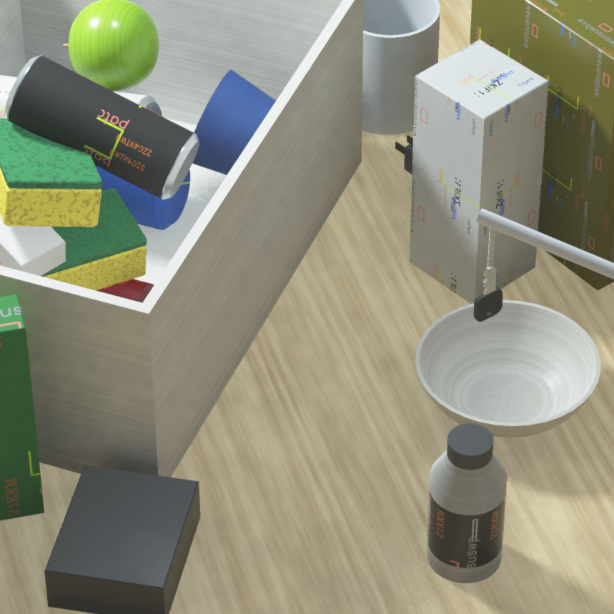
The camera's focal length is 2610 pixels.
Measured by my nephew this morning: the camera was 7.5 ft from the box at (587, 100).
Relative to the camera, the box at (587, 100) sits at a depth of 7.5 ft.
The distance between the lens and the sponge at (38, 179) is 7.3 ft.
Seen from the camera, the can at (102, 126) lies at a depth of 7.4 ft.
